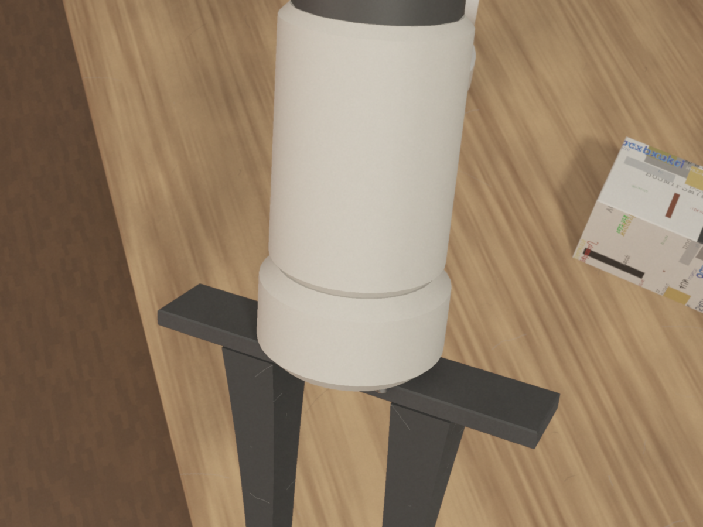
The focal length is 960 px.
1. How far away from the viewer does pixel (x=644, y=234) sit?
66.4 cm
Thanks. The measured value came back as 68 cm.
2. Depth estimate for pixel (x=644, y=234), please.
68 cm
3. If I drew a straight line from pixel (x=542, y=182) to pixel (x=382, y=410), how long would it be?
23.7 cm
